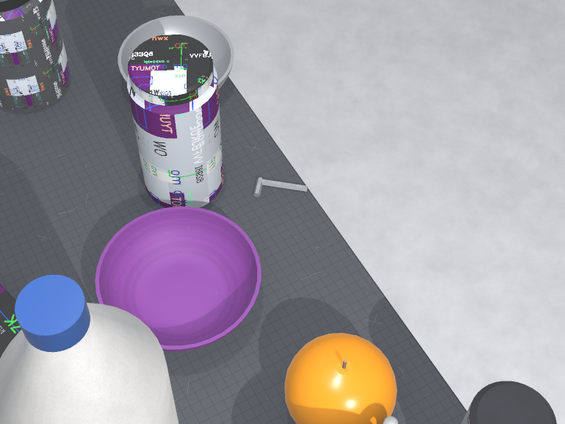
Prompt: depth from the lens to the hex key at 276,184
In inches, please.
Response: 31.8

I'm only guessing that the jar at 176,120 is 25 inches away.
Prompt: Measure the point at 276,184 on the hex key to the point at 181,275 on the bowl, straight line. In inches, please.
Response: 4.9

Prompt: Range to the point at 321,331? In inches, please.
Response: 28.7

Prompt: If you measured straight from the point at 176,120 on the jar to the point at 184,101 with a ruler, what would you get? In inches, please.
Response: 0.7

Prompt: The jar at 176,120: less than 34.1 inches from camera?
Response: Yes

